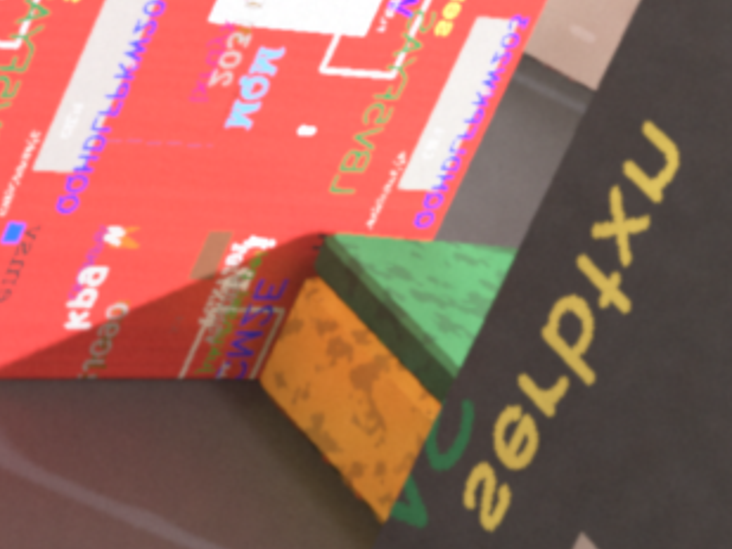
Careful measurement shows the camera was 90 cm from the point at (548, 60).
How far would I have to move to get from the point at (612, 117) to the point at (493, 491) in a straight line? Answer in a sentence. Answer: A straight line from the point at (612, 117) to the point at (493, 491) would be 5.8 cm long.
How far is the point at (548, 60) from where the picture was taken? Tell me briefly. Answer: The depth of the point at (548, 60) is 90 cm.
